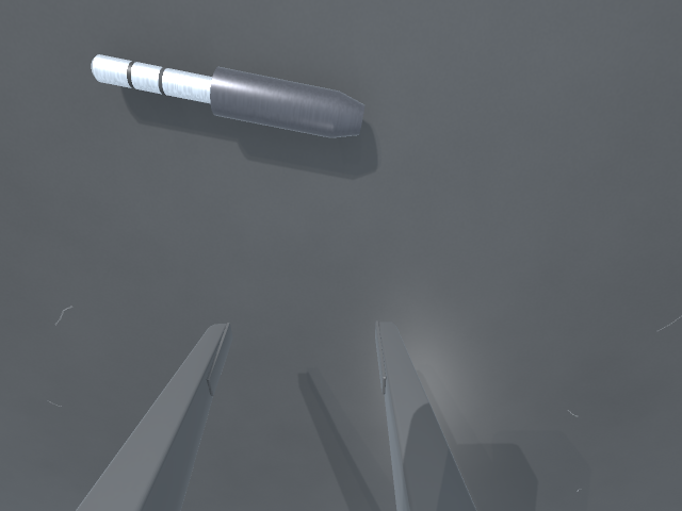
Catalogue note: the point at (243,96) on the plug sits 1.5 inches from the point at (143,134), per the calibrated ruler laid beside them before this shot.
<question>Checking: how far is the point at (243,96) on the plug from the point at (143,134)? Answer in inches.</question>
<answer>1.5 inches</answer>
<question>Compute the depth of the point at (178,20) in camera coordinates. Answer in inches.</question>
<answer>about 4 inches</answer>
